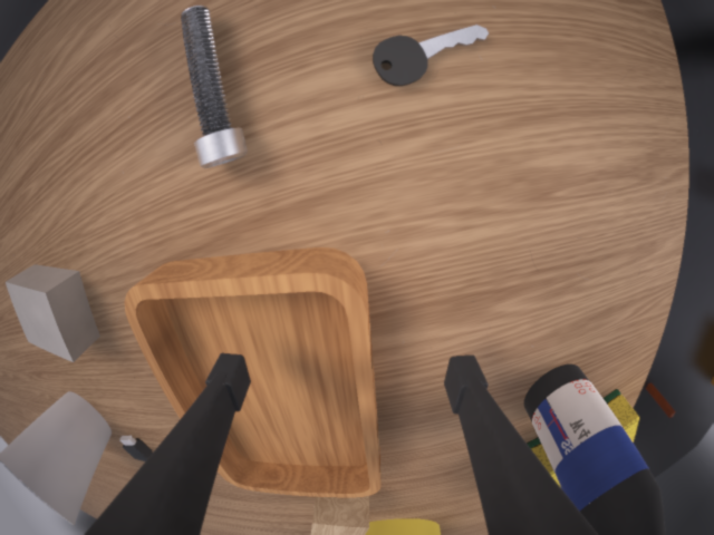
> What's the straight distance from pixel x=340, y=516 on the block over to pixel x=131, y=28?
31.5 centimeters.
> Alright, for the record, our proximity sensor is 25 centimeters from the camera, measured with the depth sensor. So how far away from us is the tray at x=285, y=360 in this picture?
14.3 centimeters.
